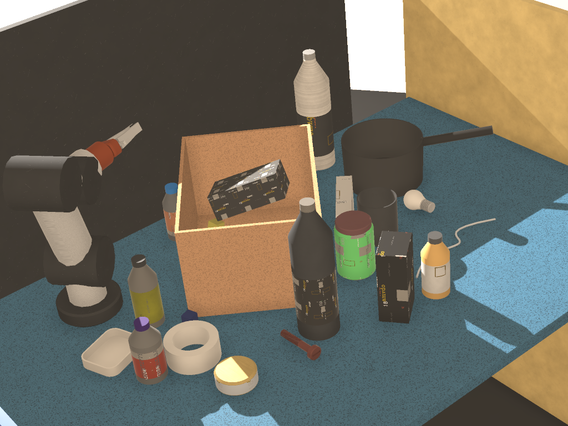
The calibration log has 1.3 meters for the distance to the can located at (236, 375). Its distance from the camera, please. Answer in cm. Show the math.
Distance = 130.0 cm (given)
So the depth is 130.0 cm.
